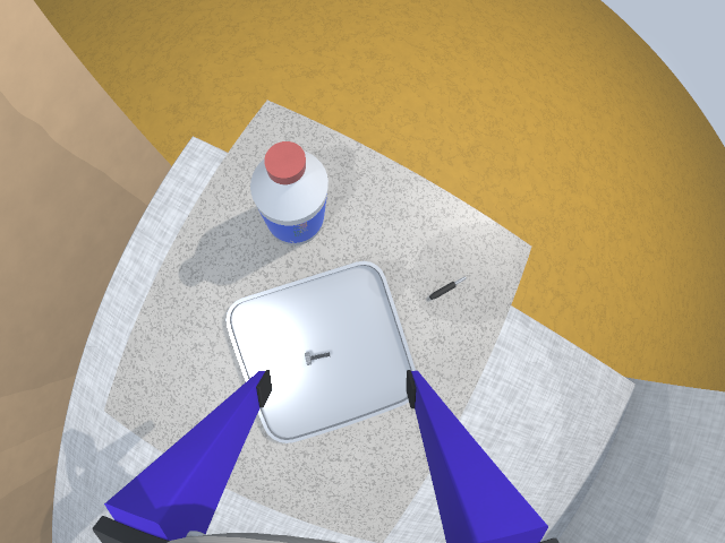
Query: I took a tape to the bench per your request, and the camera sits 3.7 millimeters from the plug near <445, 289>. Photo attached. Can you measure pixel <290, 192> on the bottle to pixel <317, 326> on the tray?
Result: 171 millimeters
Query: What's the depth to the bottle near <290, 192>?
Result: 241 millimeters
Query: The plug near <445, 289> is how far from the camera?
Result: 3.7 millimeters can't be right. It looks like about 382 millimeters.
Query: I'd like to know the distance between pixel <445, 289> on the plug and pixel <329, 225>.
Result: 158 millimeters
